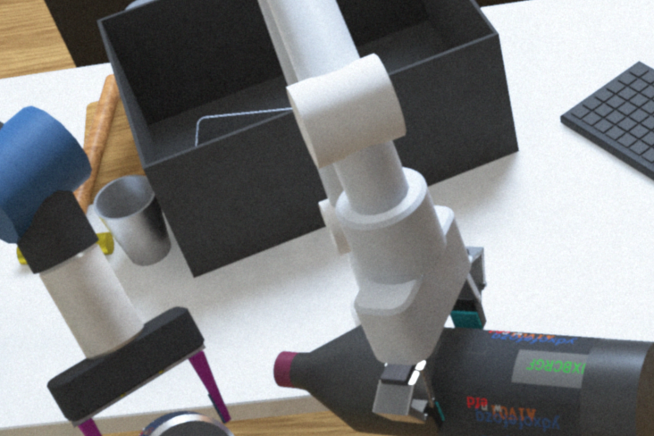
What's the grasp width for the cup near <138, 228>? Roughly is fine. 6 cm
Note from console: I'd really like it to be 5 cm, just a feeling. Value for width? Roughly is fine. 6 cm
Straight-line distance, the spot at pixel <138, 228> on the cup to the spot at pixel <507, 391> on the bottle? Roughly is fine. 63 cm
